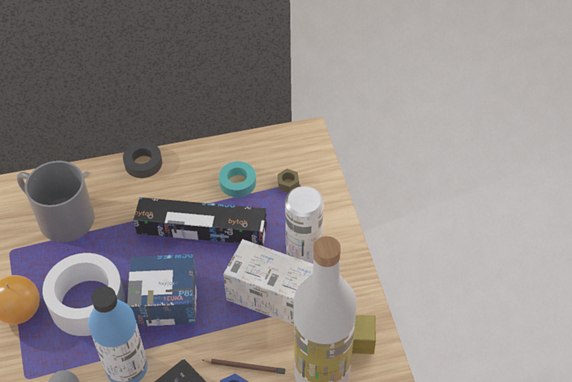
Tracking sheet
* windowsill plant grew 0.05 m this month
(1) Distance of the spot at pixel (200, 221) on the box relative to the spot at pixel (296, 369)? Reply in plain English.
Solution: My estimate is 0.28 m.
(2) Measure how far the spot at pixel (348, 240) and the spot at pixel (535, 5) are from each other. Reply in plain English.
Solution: My estimate is 1.87 m.
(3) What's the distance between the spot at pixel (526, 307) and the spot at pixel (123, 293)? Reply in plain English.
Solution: approx 1.28 m
